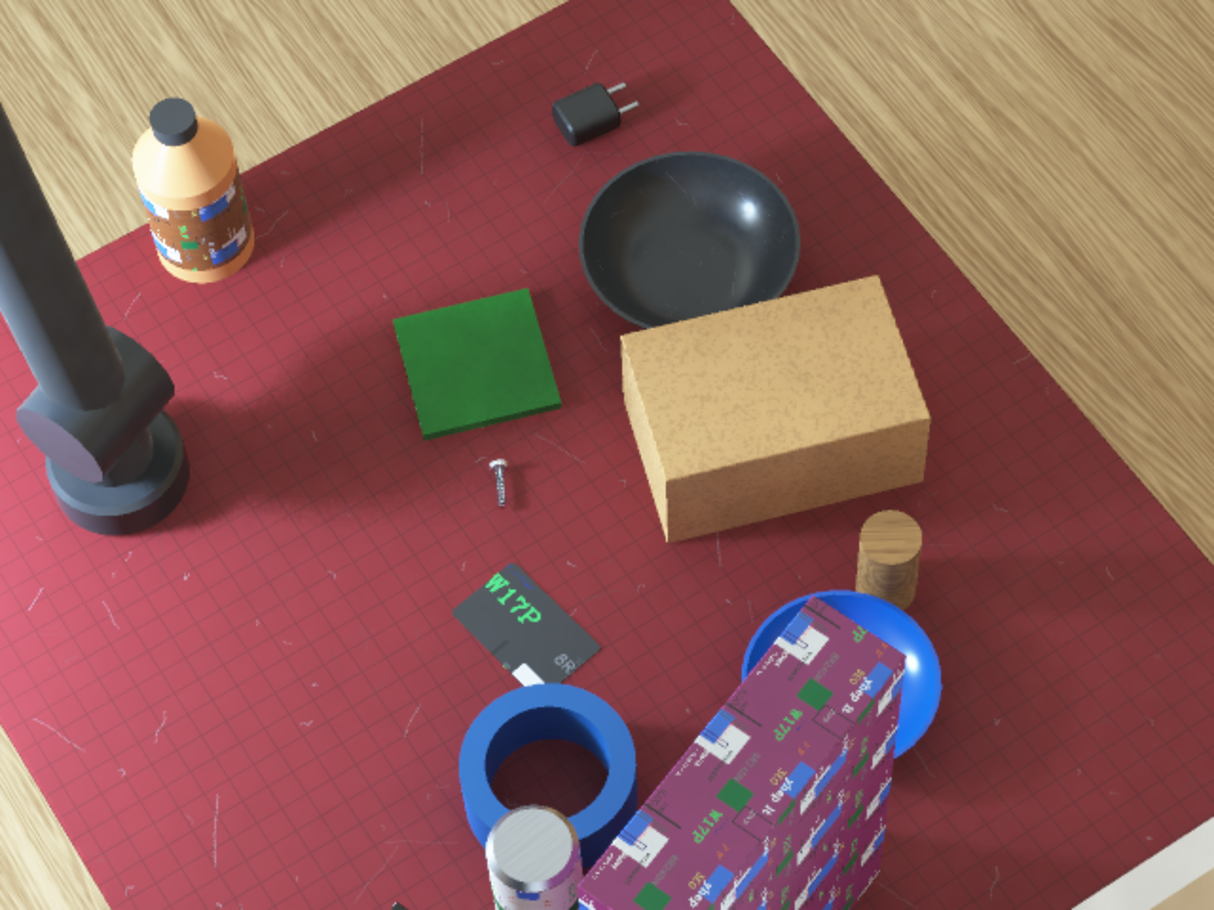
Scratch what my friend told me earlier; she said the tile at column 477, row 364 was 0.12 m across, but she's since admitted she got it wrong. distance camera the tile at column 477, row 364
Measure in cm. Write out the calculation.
Actual size ≈ 9.4 cm
Opposite edges: (409, 380), (545, 347)
Apparent size = √((545 - 409)² + (380 - 347)²) = 140 px
Focal length ≈ 2960 px
Distance = focal length × actual size / apparent size = 2960 × 9.4 / 140 = 198.7 cm
